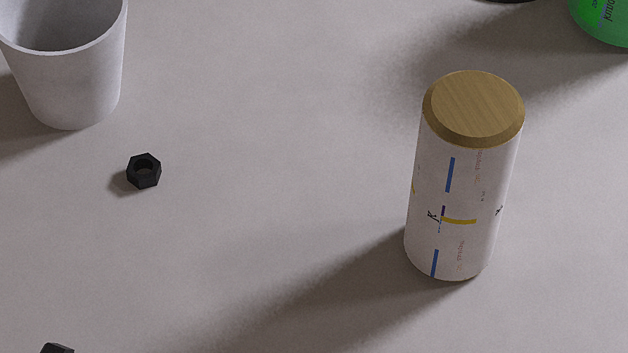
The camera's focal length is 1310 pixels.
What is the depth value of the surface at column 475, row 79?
69.2 cm

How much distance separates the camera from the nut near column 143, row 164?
81.6 cm

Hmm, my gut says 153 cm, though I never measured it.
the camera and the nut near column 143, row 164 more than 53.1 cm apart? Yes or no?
Yes

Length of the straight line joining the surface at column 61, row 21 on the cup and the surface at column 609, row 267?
37.6 cm

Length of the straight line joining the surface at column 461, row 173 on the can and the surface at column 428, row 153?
2 cm

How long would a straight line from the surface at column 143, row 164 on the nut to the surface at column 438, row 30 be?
22.6 cm

